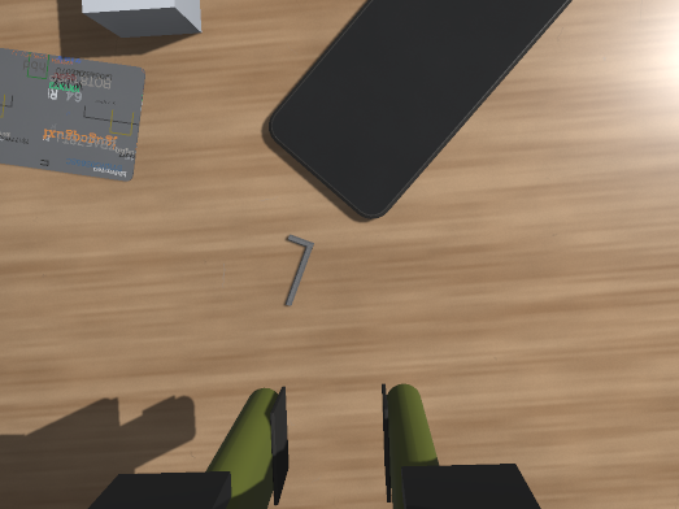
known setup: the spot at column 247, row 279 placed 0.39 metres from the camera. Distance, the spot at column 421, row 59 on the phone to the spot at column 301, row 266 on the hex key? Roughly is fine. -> 0.14 metres
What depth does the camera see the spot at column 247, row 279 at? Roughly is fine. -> That's 0.39 metres.
